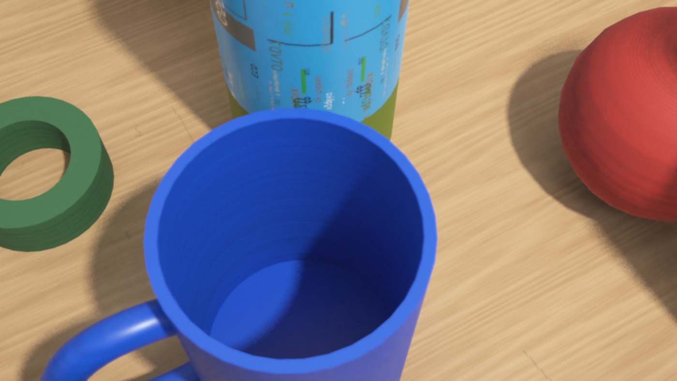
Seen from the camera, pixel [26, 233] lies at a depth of 26.5 centimeters.
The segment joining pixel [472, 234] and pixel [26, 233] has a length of 15.3 centimeters.
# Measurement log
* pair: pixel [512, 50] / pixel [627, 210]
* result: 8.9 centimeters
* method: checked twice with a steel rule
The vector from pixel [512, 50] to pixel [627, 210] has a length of 8.9 centimeters.
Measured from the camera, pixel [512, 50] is 32.1 centimeters away.
